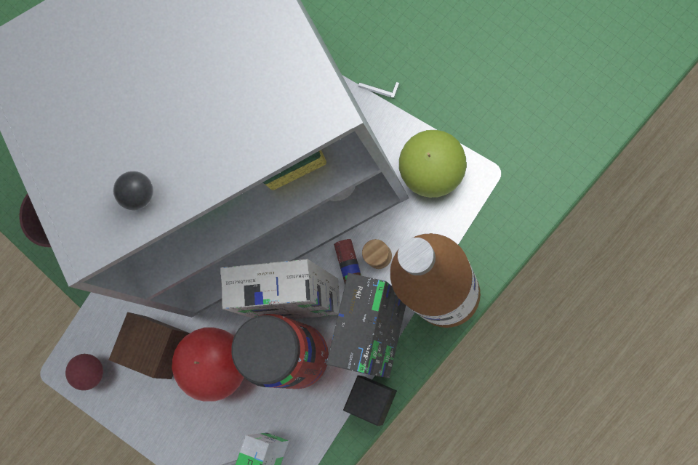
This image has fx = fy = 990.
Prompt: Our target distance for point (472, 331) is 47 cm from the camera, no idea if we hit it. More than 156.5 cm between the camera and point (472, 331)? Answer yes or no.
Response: Yes.

